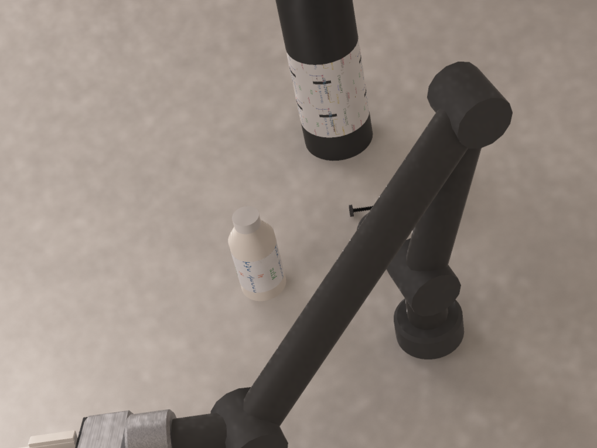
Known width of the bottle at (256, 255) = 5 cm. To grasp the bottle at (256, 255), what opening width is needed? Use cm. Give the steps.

Physical size ≈ 5.0 cm (from the question)
There's nothing to calculate: the width is 5.0 cm.
